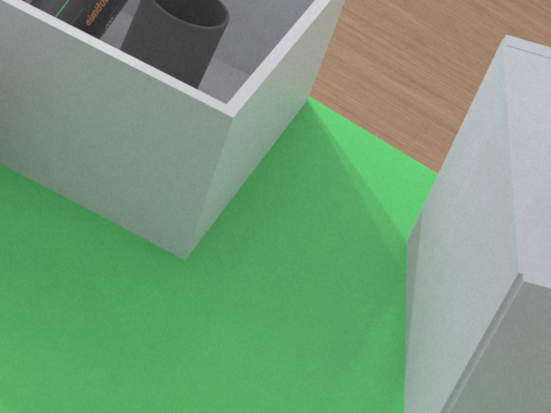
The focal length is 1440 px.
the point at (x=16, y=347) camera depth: 45.9 inches.
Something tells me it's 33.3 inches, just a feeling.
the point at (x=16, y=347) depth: 45.9 inches.
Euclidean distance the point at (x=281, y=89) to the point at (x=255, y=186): 4.3 inches.
